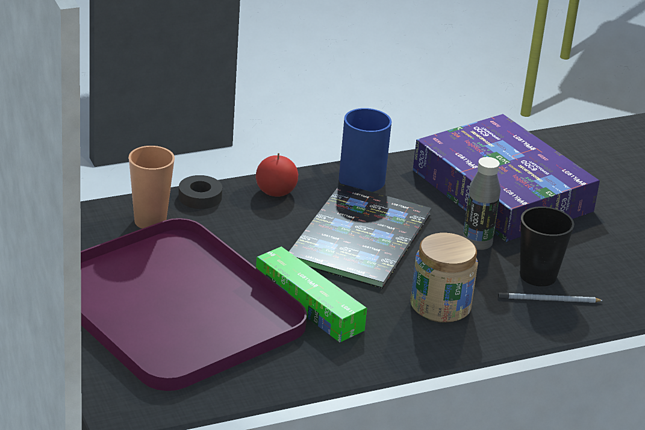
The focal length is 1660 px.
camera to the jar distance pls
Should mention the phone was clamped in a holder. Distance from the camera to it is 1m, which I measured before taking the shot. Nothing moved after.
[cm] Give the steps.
Distance from the camera ≈ 100.0 cm (from the question)
No estimate is needed, so the answer is 100.0 cm.
